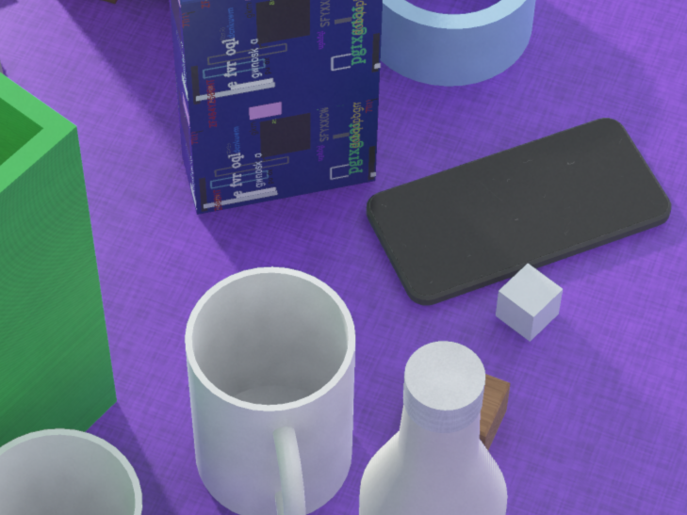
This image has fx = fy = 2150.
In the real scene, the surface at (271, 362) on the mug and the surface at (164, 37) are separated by 237 millimetres, point to point.
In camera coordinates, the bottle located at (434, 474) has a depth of 828 millimetres.
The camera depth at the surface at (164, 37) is 1190 millimetres.
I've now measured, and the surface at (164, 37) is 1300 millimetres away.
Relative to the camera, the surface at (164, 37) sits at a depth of 1300 millimetres.
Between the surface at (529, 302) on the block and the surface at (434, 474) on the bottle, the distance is 275 millimetres.
